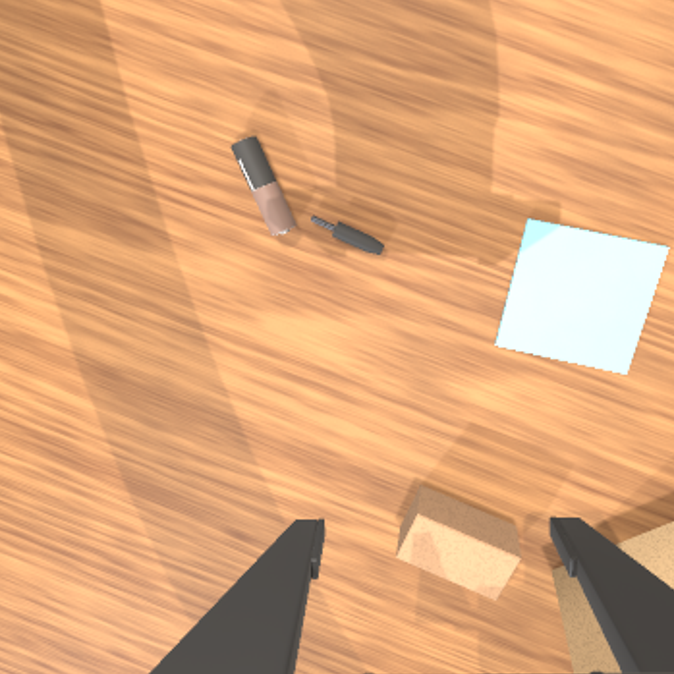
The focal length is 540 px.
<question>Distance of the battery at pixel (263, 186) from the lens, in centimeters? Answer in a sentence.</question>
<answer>Along the camera's viewing axis, the battery at pixel (263, 186) is 27 centimetres out.</answer>
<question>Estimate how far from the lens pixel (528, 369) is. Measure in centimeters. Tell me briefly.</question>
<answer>The scene depth at pixel (528, 369) is 29 centimetres.</answer>
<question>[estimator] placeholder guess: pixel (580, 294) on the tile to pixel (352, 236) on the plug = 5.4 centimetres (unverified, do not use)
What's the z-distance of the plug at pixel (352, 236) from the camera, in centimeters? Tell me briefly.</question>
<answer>The plug at pixel (352, 236) sits 27.5 centimetres from the camera.</answer>
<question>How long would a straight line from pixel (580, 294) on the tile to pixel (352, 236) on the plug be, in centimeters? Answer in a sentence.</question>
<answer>Going straight from pixel (580, 294) on the tile to pixel (352, 236) on the plug covers 12.1 centimetres.</answer>
